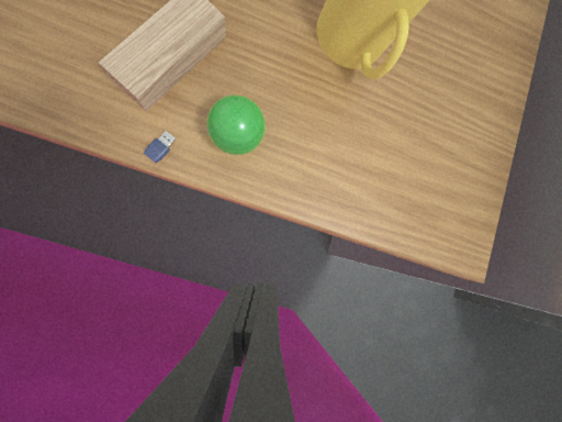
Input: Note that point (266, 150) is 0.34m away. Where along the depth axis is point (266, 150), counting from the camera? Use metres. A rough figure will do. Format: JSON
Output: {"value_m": 0.34}
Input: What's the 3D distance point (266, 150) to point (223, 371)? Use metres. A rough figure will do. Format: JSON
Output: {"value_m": 0.29}
